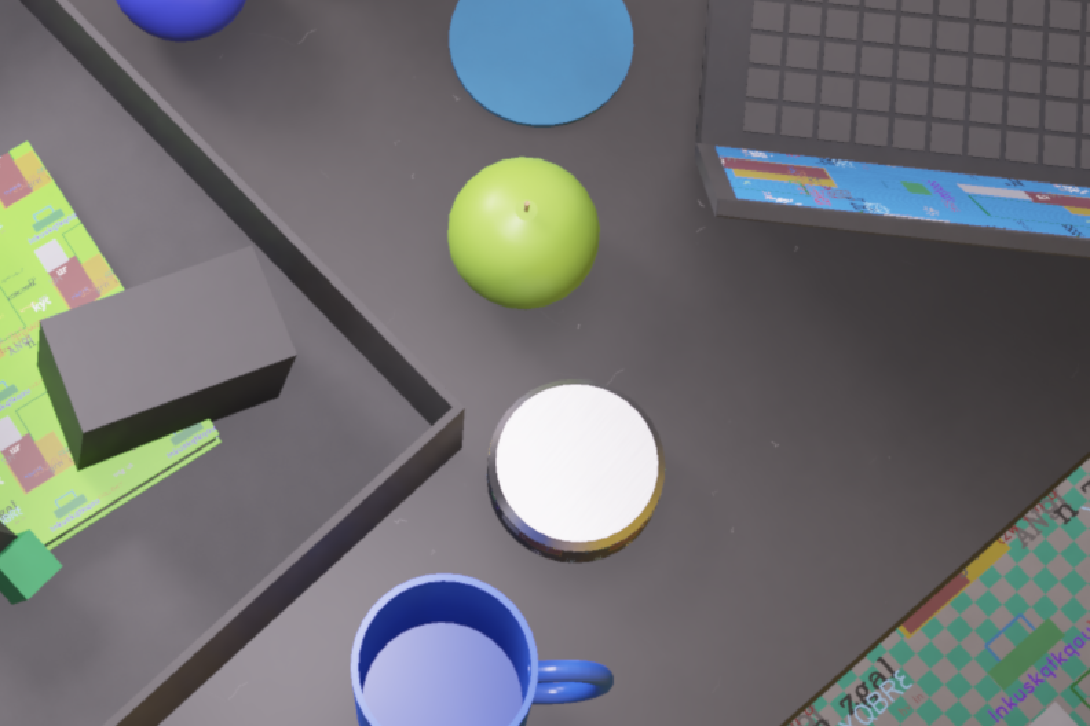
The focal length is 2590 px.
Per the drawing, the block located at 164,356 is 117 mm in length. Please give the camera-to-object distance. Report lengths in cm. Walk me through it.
Physical size = 11.7 cm, as given
Edge pixels: (50, 398), (280, 314)
Apparent size = √((280 - 50)² + (398 - 314)²) = 245 px
Distance from the camera = focal length · physical size / apparent size = 2590 · 11.7 / 245 = 123.7 cm
